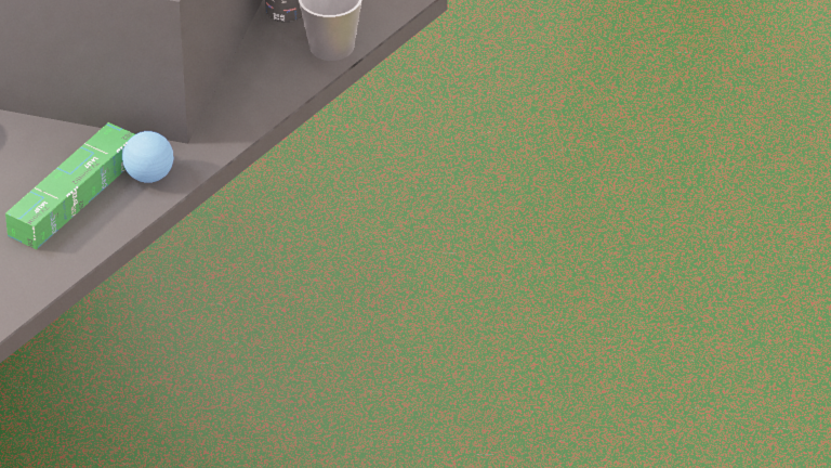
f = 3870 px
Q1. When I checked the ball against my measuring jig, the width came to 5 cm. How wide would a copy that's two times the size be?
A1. 10 cm.

